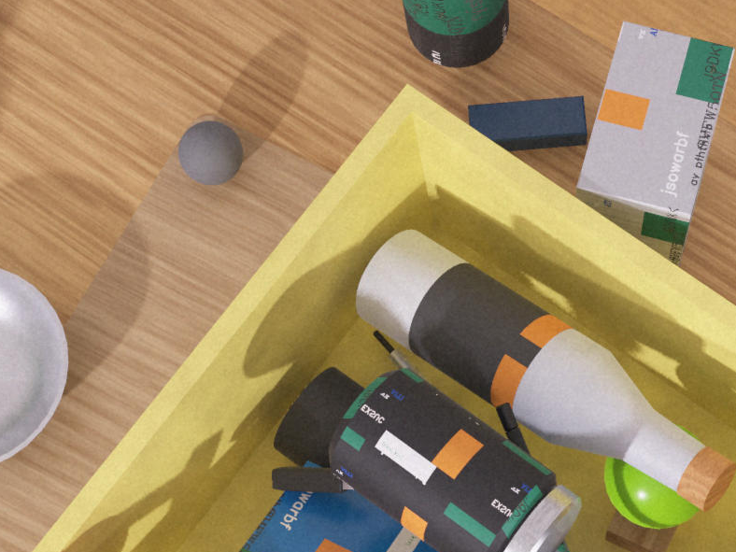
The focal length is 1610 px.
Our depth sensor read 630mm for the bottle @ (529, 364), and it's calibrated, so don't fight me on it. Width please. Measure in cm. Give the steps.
Distance from the camera = 63.0 cm (given)
Edges: (517, 422), (577, 331)
Span in pixels = √((577 - 517)² + (422 - 331)²) = 109 px
Actual span = distance from the camera · span in pixels / focal length = 63.0 · 109 / 1610 = 4.3 cm
